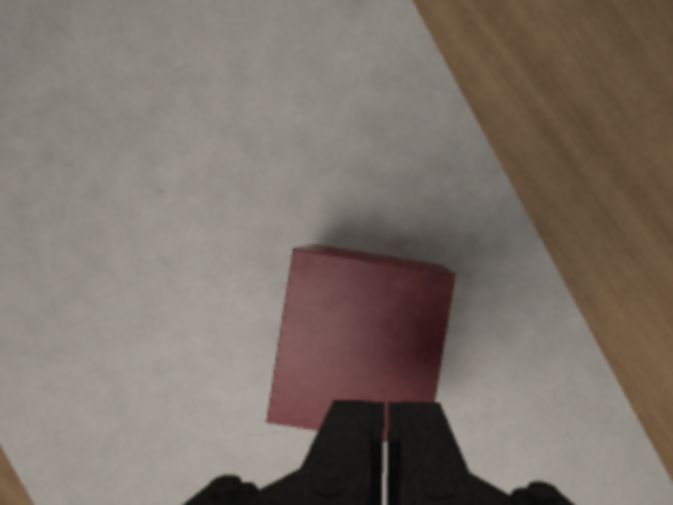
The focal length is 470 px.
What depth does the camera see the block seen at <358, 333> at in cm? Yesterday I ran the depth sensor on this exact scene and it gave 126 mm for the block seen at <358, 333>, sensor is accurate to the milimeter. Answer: 12.6 centimetres
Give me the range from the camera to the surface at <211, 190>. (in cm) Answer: ~16.5 centimetres
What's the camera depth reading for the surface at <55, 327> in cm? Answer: ~17.5 centimetres
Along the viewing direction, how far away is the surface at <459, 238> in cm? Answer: ~15.6 centimetres
